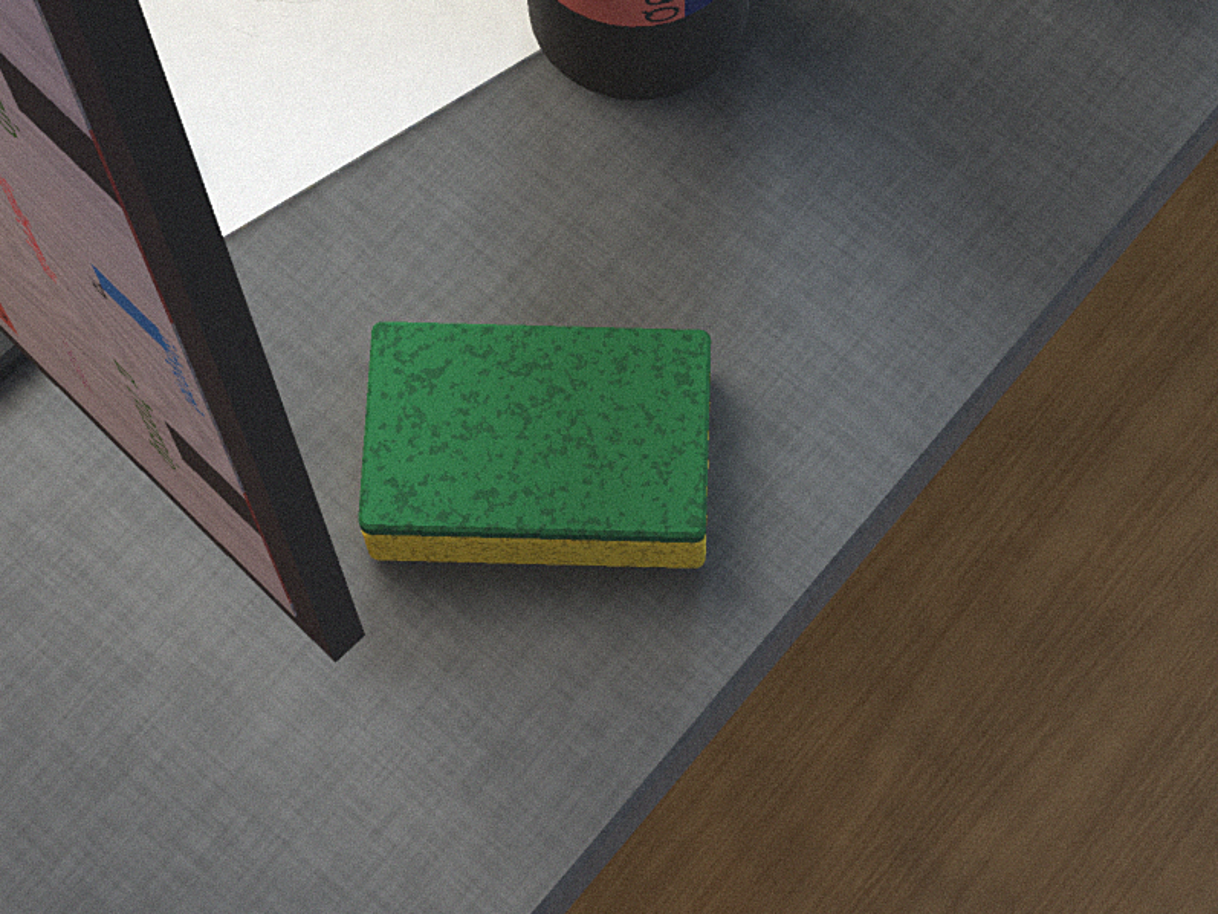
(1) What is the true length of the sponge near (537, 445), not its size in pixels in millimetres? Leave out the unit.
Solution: 85
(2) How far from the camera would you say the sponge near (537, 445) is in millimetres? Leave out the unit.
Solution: 708
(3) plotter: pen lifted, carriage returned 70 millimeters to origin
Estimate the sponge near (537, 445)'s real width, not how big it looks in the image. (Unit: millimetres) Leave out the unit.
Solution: 59
